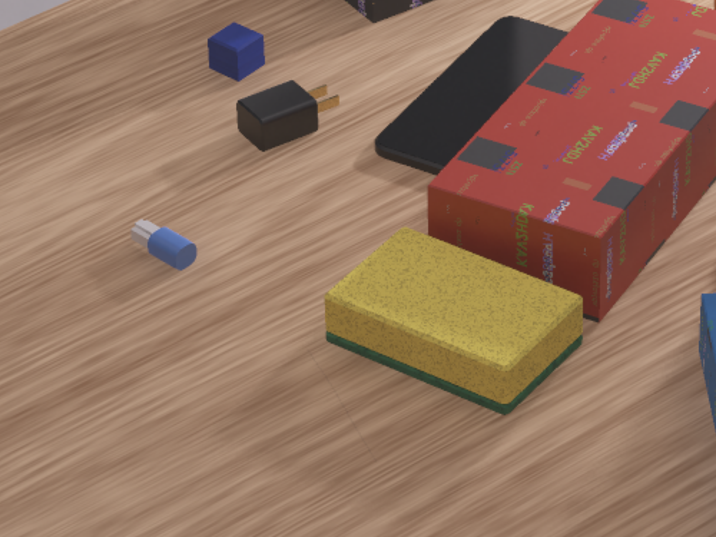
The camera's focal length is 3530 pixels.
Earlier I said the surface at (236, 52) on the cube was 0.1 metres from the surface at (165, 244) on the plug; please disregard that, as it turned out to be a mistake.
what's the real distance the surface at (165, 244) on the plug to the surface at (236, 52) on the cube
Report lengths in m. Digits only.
0.18
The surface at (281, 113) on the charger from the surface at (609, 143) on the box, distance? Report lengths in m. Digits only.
0.2
